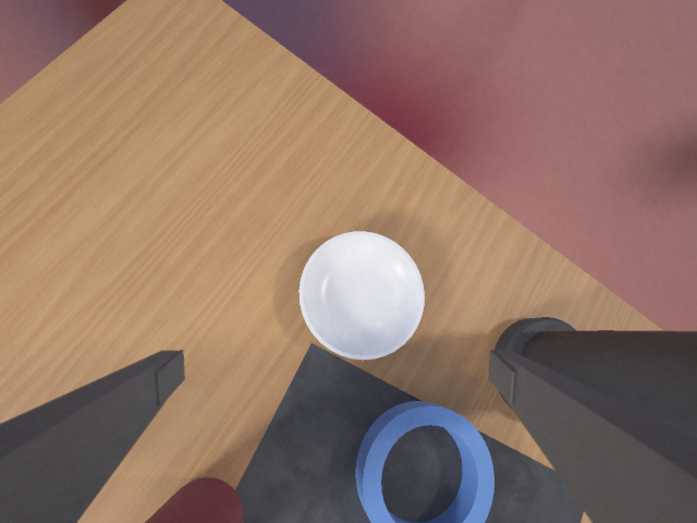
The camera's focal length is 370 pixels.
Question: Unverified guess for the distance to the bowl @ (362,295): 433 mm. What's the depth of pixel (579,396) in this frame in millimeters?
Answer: ~84 mm.

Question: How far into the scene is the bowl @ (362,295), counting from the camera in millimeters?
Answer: ~313 mm.

